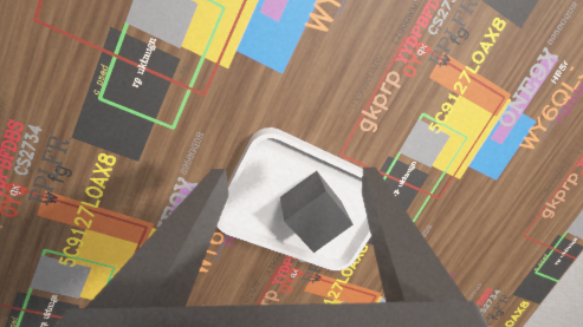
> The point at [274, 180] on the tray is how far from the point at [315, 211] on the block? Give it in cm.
4.2
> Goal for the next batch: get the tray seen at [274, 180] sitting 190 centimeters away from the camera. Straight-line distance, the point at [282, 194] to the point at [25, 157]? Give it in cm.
16.3
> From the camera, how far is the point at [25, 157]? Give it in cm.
23.7
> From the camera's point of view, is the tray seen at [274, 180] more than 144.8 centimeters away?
no
